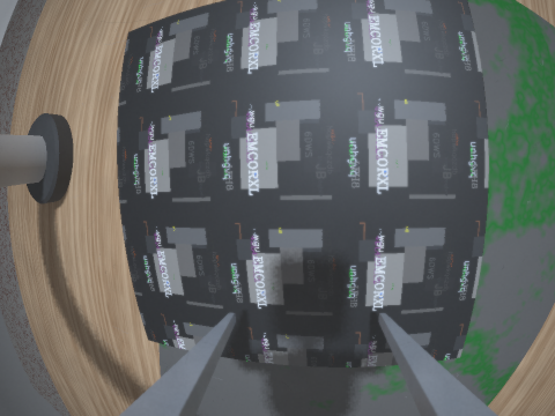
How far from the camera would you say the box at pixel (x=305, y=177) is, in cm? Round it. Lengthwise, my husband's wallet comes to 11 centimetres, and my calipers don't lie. Depth: 12 centimetres.
